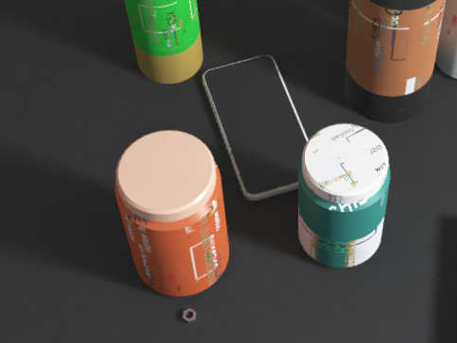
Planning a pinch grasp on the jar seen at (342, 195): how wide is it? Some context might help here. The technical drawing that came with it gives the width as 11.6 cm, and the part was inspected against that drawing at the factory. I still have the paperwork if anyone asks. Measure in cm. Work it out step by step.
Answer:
Real span ~ 11.6 cm, as given
So the width is 11.6 cm.
